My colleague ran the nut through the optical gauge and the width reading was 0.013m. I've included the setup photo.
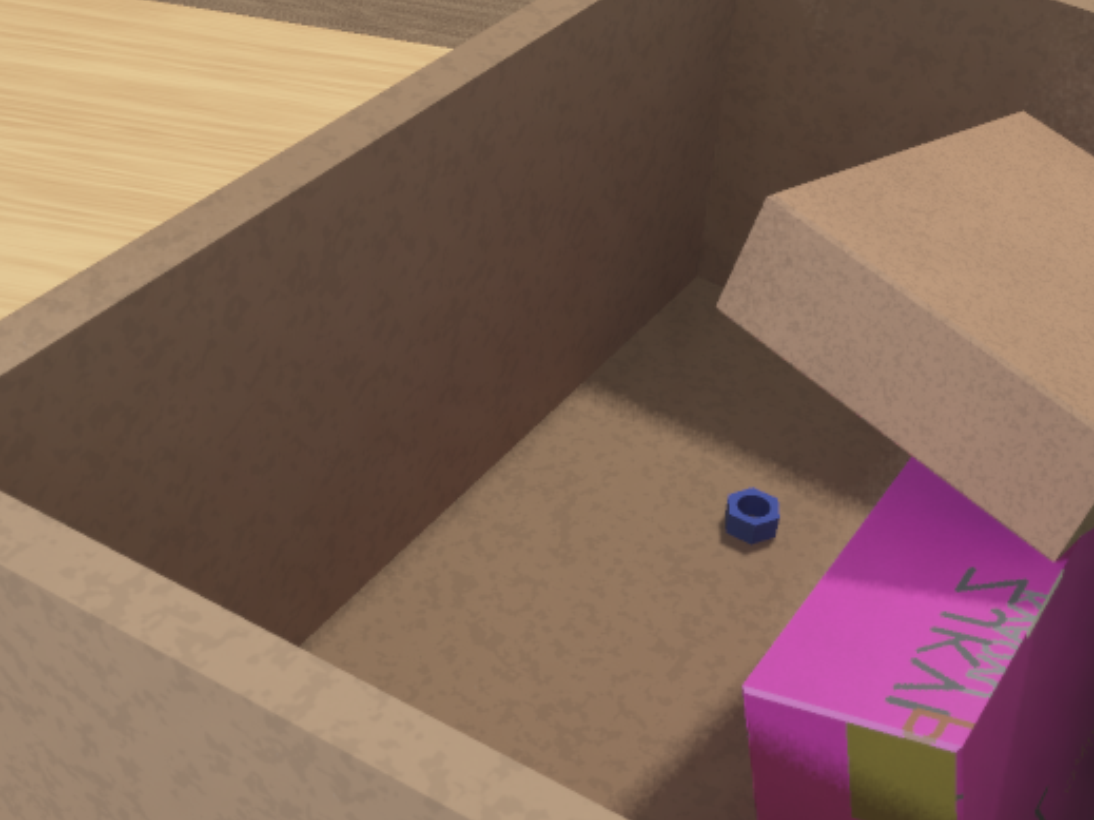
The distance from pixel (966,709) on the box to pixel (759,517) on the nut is 0.157m.
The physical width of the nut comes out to 0.013m.
